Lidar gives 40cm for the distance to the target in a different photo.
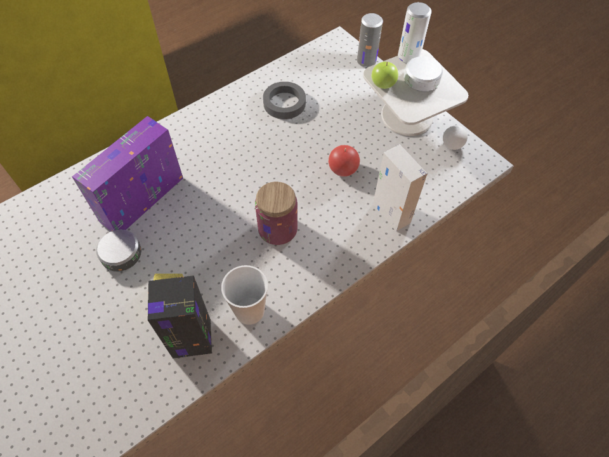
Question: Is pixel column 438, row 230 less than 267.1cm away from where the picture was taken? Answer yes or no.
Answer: yes

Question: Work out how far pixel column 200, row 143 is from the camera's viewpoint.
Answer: approximately 127cm

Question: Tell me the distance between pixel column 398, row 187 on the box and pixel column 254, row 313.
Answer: approximately 37.3cm

